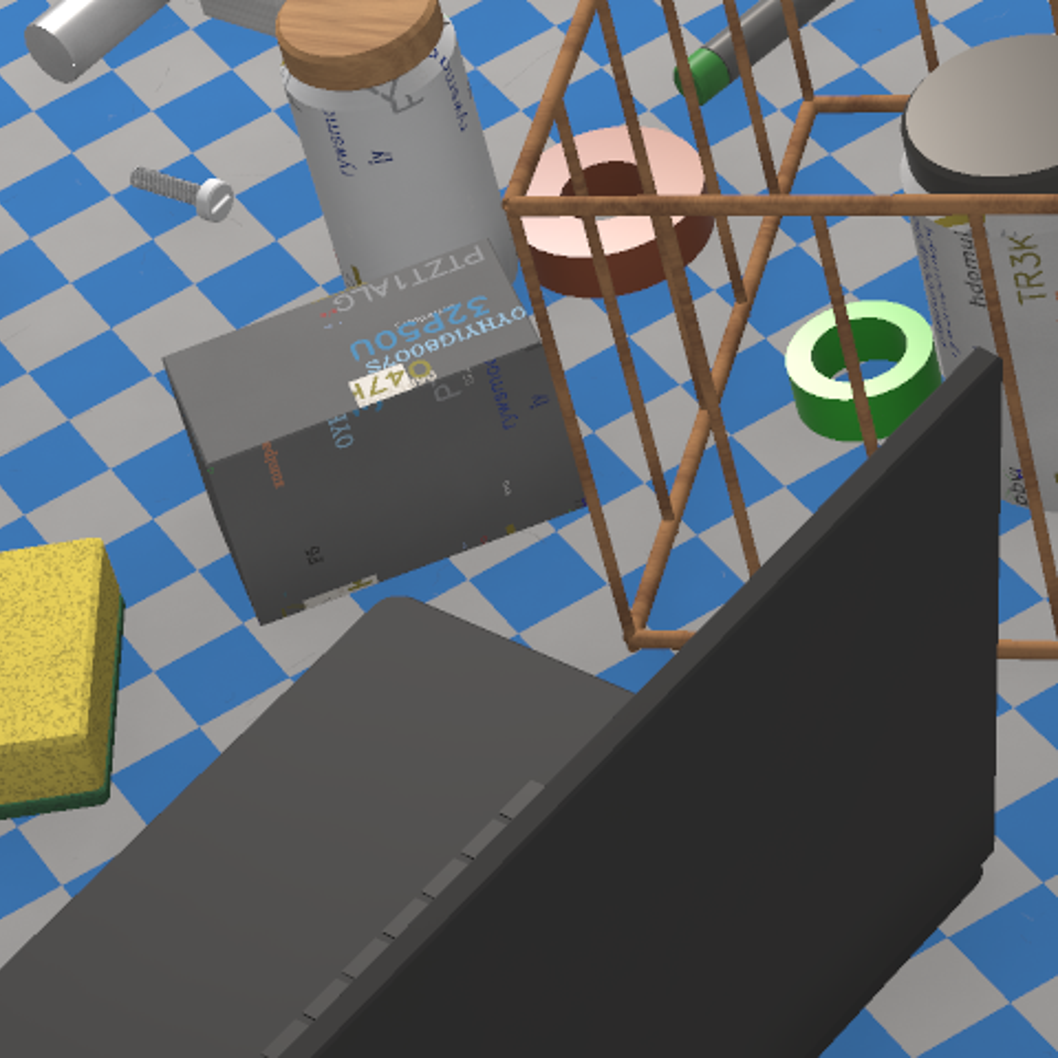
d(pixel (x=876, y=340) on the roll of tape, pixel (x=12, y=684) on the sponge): 31cm
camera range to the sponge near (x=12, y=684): 182cm
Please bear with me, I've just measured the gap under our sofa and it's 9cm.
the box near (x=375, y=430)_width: 12cm
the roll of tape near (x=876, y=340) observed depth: 187cm
